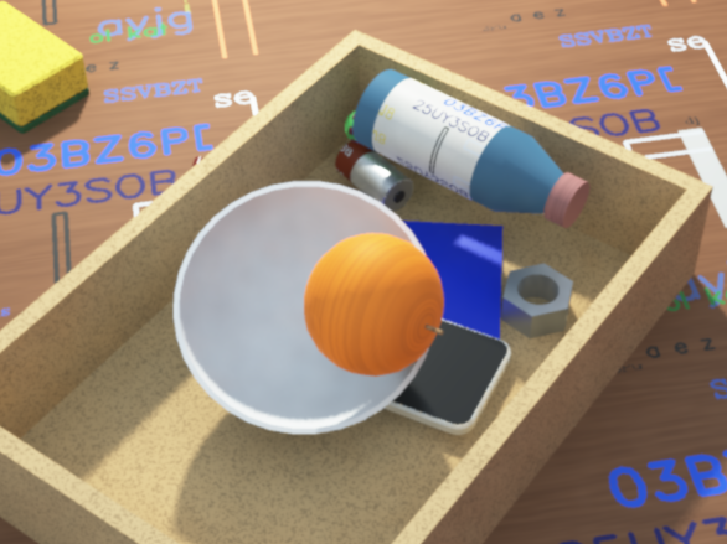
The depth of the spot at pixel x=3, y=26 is 104.3 centimetres.
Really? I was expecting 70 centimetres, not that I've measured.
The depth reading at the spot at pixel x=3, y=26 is 104.3 centimetres.
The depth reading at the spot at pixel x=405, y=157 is 89.5 centimetres.
